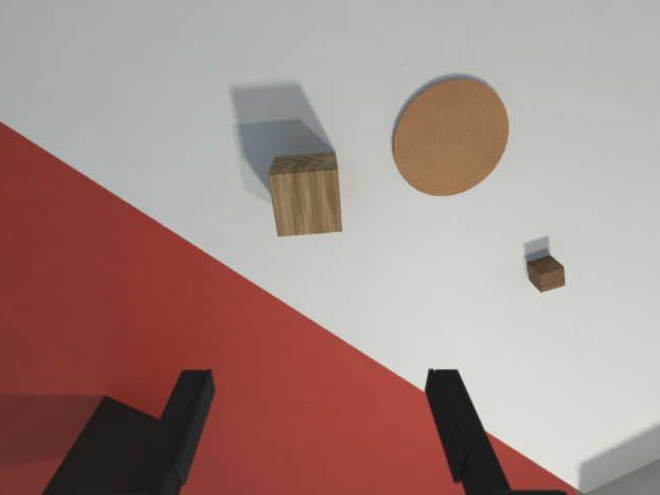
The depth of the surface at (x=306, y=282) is 39.4 cm.
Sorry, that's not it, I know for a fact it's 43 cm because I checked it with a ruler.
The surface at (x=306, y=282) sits 43 cm from the camera.
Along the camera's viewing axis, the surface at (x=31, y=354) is 144.6 cm out.
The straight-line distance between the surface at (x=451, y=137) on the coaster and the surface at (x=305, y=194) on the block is 15.8 cm.
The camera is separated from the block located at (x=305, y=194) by 31.2 cm.
